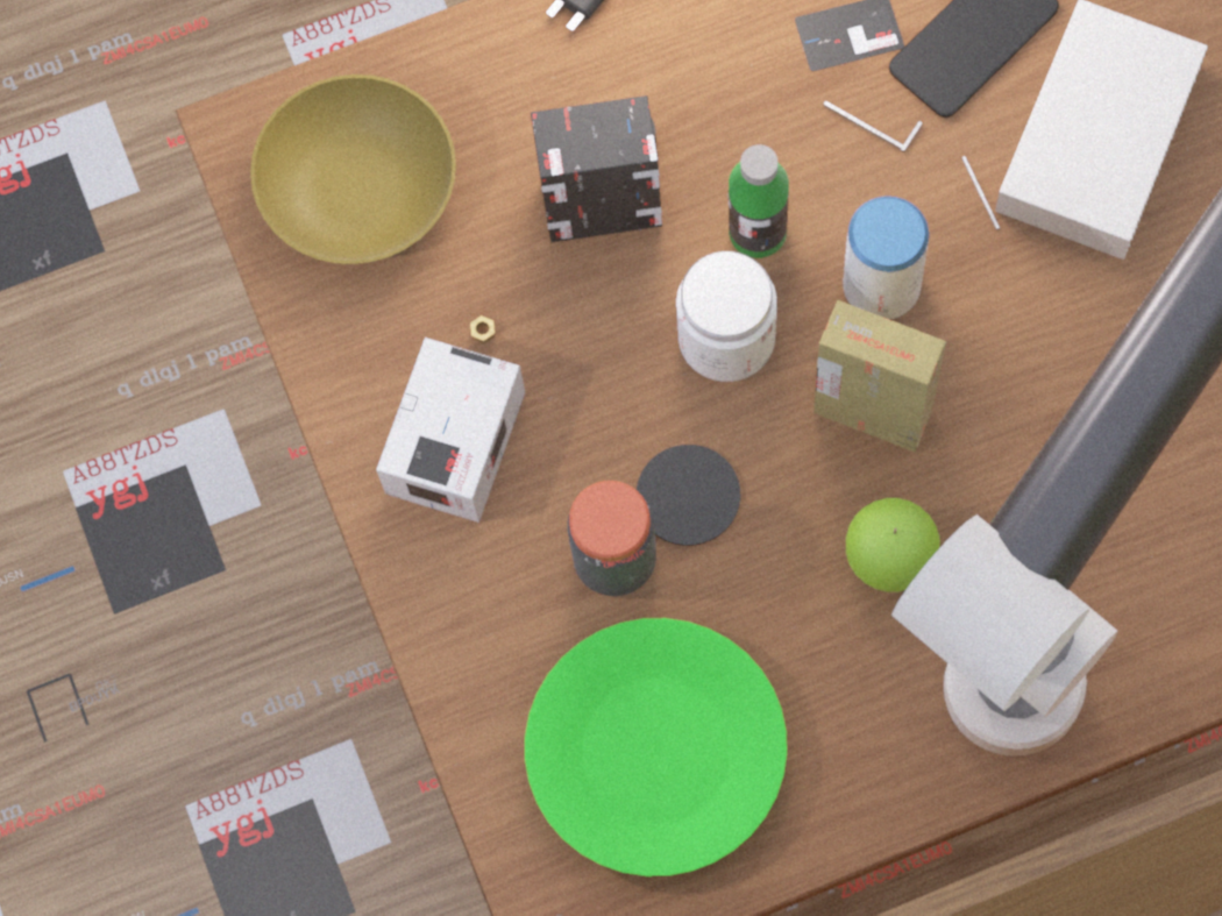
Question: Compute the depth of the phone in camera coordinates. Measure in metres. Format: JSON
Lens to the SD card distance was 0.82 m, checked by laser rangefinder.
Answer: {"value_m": 2.57}

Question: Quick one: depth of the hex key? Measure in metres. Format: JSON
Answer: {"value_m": 2.55}

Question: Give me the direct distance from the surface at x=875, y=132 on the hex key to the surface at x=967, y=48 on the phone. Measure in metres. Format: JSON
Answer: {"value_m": 0.11}

